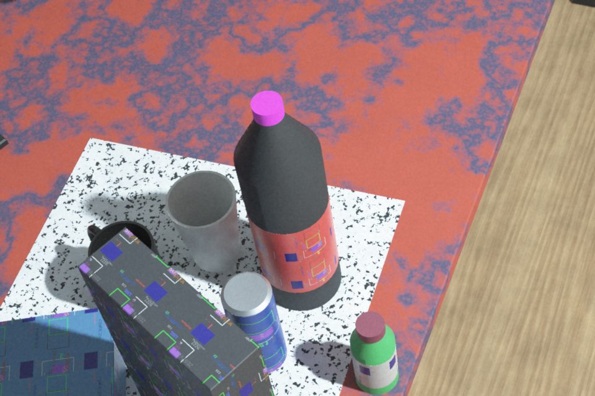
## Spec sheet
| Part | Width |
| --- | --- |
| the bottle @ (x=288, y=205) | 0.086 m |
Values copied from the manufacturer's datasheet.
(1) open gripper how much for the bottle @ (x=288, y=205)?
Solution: 0.086 m
